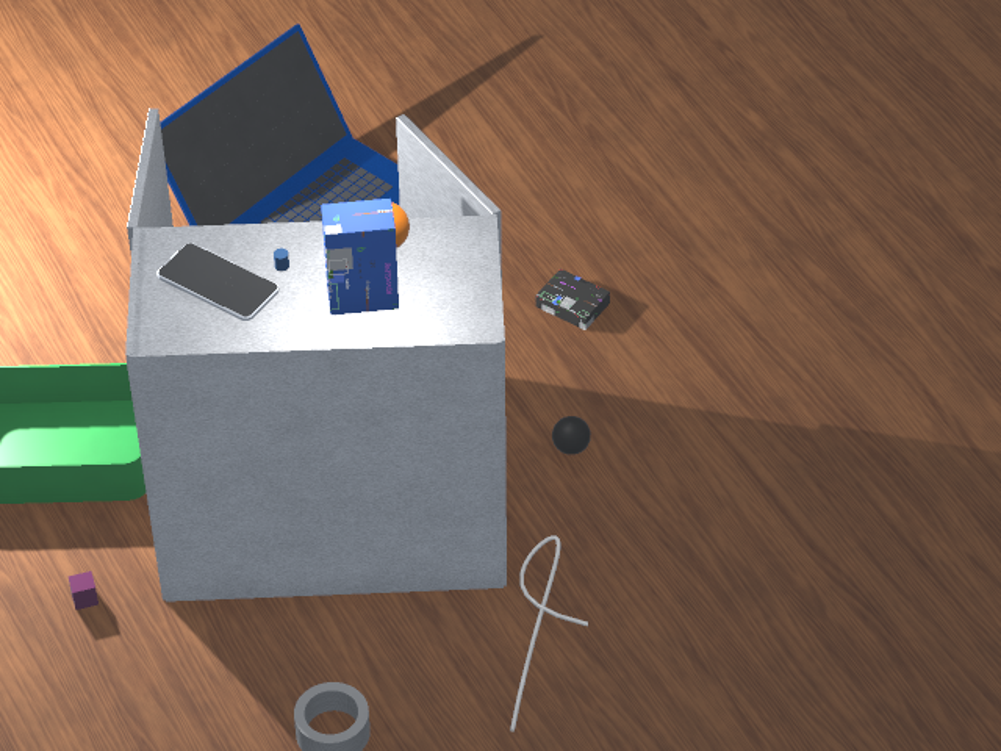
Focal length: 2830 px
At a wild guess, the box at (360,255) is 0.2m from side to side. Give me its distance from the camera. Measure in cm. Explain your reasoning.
Physical size ≈ 9.3 cm
Endpoints: (326, 259), (396, 254)
Size in pixels = sqrt((396 - 326)^2 + (259 - 254)^2) = 70 px
Distance from the camera = focal length * physical size / size in pixels = 2830 * 9.3 / 70 = 376.0 cm
